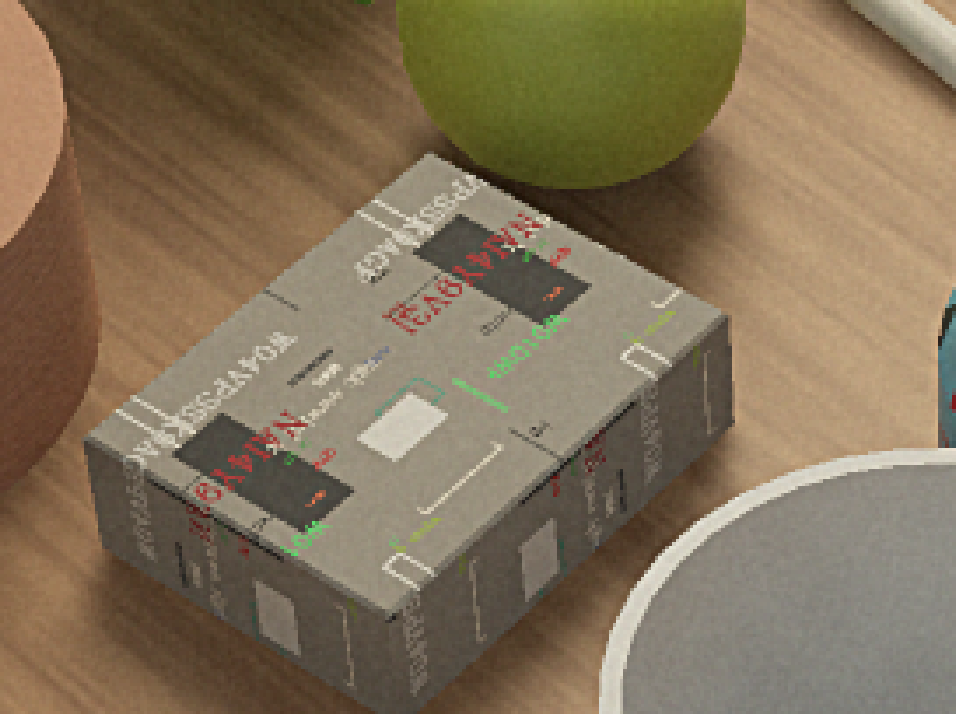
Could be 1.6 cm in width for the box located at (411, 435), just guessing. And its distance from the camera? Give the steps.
Actual span ≈ 8.9 cm
Endpoints: (208, 612), (608, 250)
Apparent span = √((608 - 208)² + (612 - 250)²) = 539 px
Focal length ≈ 5370 px
Distance = focal length · actual span / apparent span = 5370 · 8.9 / 539 = 88.7 cm
